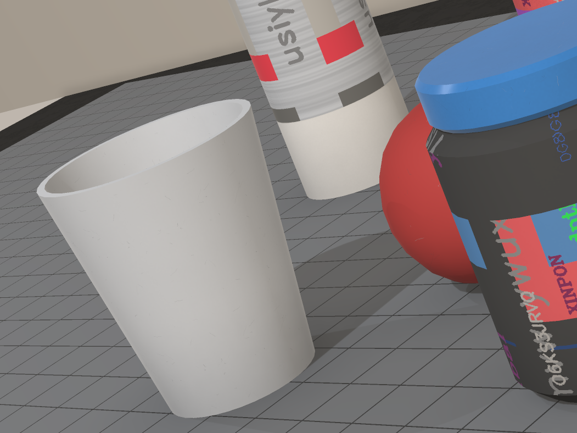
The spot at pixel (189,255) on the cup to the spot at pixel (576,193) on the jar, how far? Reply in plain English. Close to 0.163 m.
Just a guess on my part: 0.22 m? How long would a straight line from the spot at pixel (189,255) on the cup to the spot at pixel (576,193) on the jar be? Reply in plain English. 0.163 m or so.
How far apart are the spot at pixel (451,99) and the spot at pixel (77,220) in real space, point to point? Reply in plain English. About 0.164 m, straight-line.
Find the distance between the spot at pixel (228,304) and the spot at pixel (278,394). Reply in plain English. It comes to 0.038 m.
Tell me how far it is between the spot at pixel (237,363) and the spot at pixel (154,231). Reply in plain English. ~0.057 m
